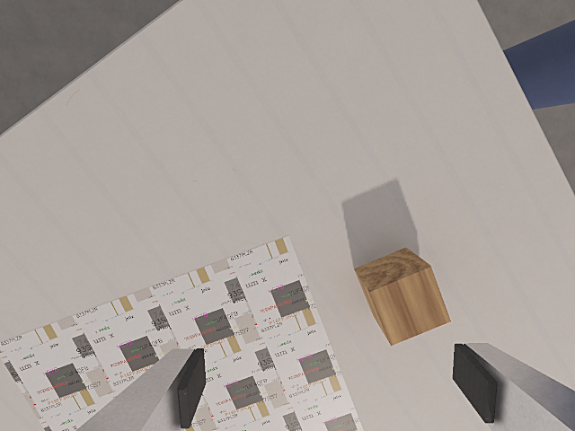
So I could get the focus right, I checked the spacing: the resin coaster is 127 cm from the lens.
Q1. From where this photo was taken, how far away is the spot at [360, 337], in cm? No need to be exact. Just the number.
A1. 24

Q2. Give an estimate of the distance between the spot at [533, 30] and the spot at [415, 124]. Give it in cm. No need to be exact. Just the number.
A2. 96

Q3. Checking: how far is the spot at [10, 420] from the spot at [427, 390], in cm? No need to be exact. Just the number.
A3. 30

